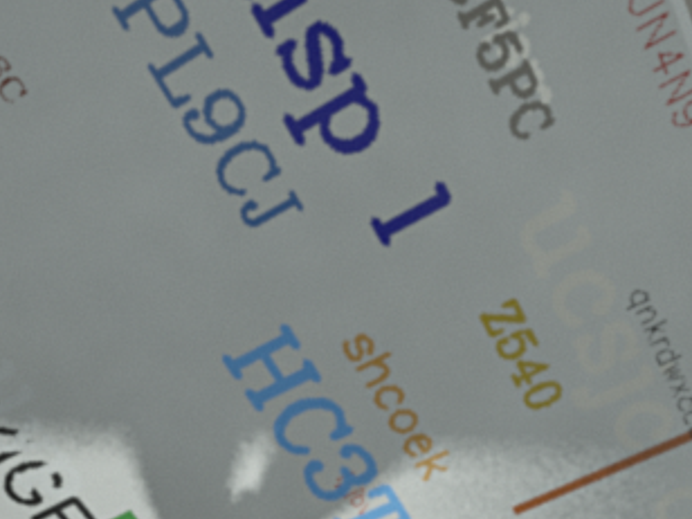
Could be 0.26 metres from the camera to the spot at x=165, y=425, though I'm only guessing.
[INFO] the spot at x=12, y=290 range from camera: 0.11 metres
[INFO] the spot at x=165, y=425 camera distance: 0.11 metres
